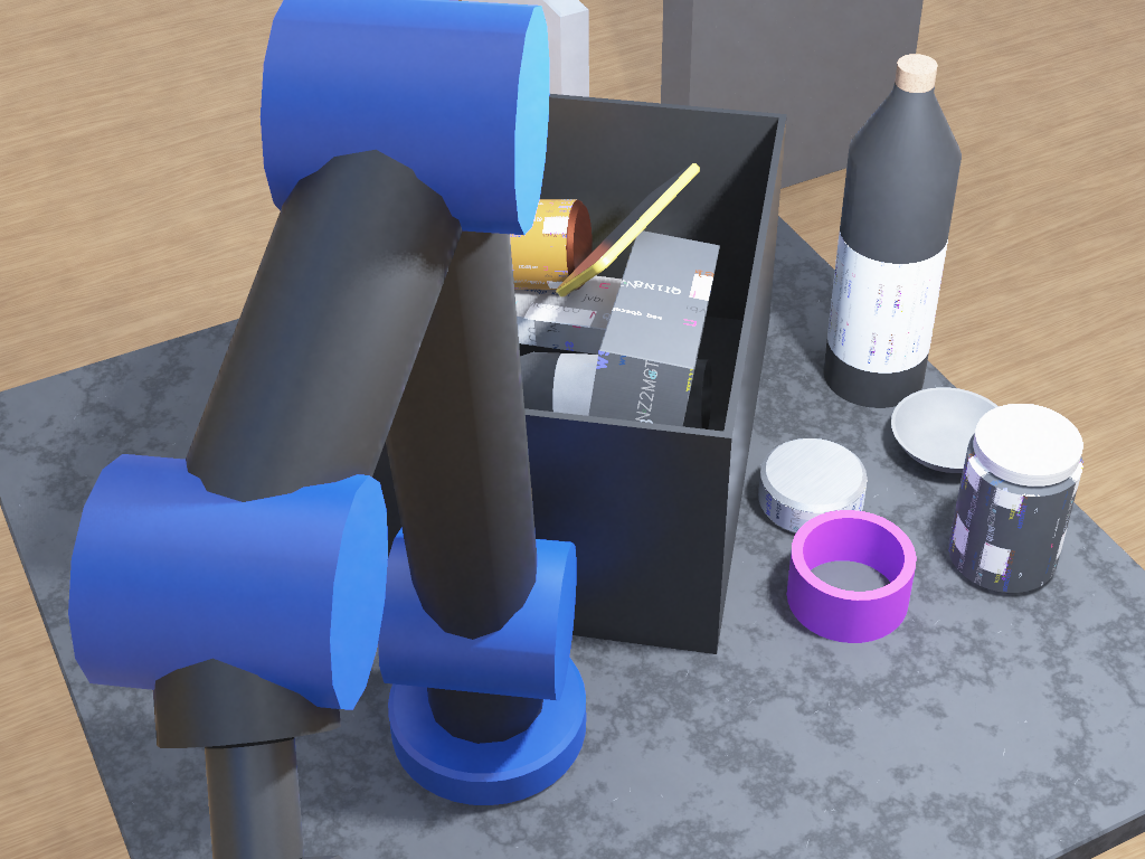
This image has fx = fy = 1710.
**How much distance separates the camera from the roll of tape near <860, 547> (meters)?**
Around 1.33 meters

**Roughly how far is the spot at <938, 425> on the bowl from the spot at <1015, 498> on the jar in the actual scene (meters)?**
Around 0.22 meters

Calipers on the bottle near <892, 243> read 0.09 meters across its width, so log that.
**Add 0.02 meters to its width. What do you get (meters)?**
0.11 meters

